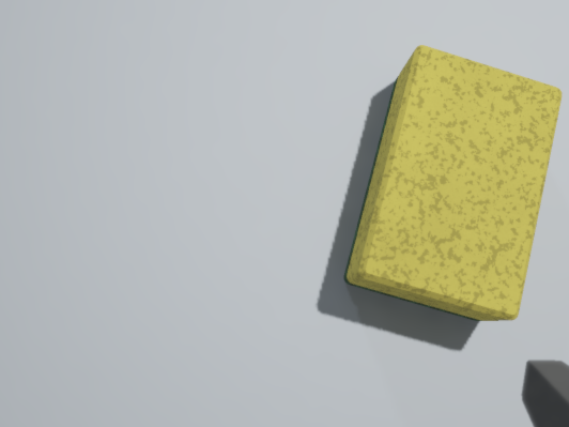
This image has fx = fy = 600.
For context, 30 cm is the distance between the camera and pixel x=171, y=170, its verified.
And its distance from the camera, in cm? 30
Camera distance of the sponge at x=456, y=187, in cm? 26.6
